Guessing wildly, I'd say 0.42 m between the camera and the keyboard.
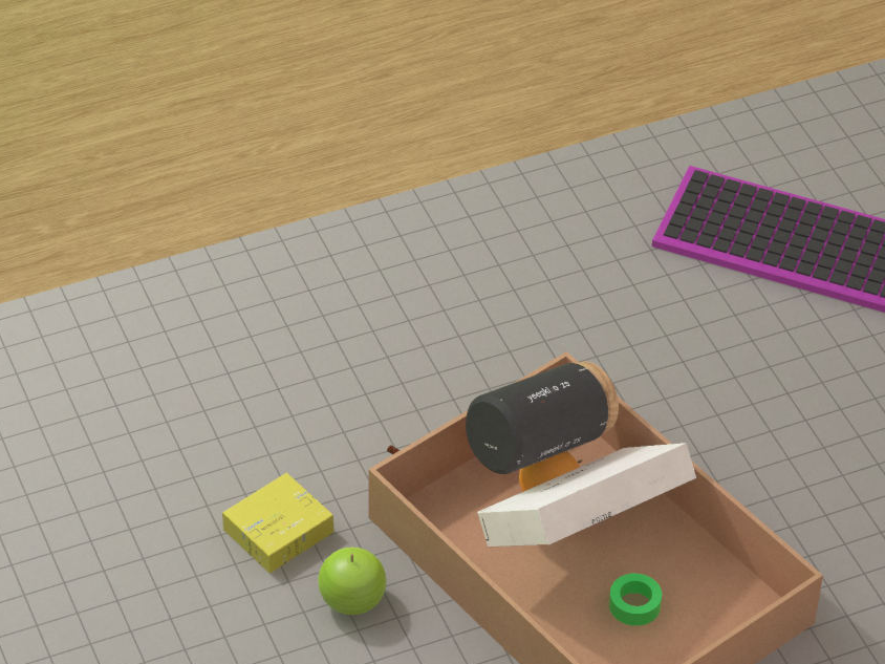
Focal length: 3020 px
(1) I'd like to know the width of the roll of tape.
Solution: Width-wise, the roll of tape comes in at 0.05 m.
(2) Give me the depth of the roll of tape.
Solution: The camera sees the roll of tape at a depth of 2.96 m.
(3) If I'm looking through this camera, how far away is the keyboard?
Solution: Relative to the camera, the keyboard sits at a depth of 3.32 m.
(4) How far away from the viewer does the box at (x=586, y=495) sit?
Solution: The distance between the lens and the box at (x=586, y=495) is 2.91 m.
